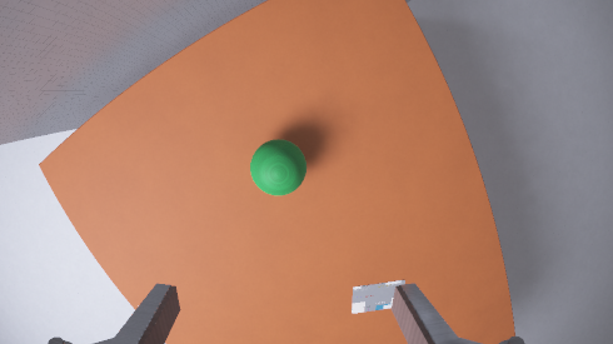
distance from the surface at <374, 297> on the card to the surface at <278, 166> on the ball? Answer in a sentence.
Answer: The direct distance between the surface at <374, 297> on the card and the surface at <278, 166> on the ball works out to 27.7 cm.
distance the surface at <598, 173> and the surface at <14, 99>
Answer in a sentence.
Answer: The segment joining the surface at <598, 173> and the surface at <14, 99> has a length of 230.2 cm.
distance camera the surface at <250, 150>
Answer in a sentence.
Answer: The surface at <250, 150> sits 39.3 cm from the camera.
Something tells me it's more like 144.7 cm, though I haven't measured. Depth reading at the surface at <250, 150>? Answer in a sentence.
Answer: The z-distance from the camera to the surface at <250, 150> is 39.3 cm.
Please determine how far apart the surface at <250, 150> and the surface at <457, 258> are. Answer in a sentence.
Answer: Taking depth into account, the surface at <250, 150> and the surface at <457, 258> are 36.9 cm apart.
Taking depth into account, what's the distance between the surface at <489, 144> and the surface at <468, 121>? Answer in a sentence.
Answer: A string stretched from the surface at <489, 144> to the surface at <468, 121> would measure 15.1 cm.
